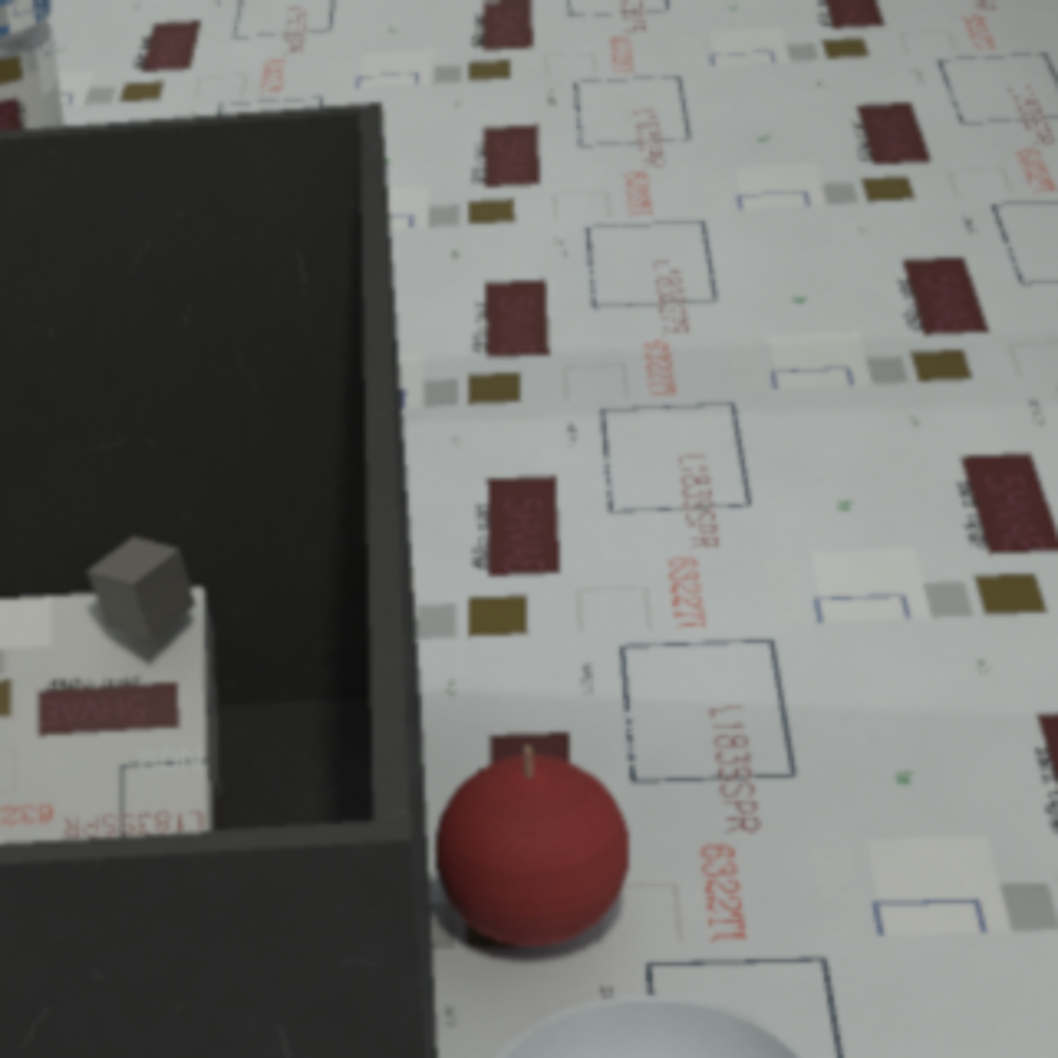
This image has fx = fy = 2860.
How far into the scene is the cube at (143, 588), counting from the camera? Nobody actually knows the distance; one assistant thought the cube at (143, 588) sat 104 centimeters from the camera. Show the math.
True span: about 2.9 cm
Endpoints: (98, 603), (186, 573)
Span in pixels = sqrt((186 - 98)^2 + (603 - 573)^2) = 93 px
Depth = focal length * true span / span in pixels = 2860 * 2.9 / 93 = 89.2 cm
